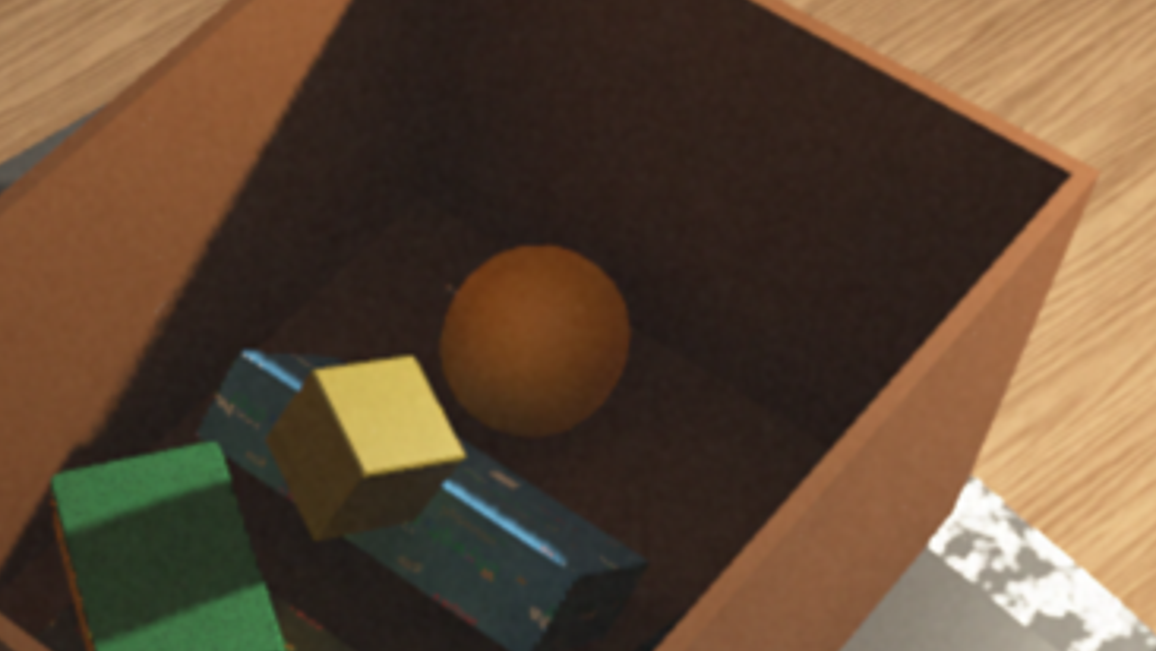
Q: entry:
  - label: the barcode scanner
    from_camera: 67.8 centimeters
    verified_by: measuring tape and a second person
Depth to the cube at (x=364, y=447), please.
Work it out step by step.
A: True size ≈ 6.3 cm
Endpoints: (289, 482), (436, 408)
Apparent size = √((436 − 289)² + (482 − 408)²) = 165 px
Focal length ≈ 2380 px
Depth = focal length × true size / apparent size = 2380 × 6.3 / 165 = 90.9 cm
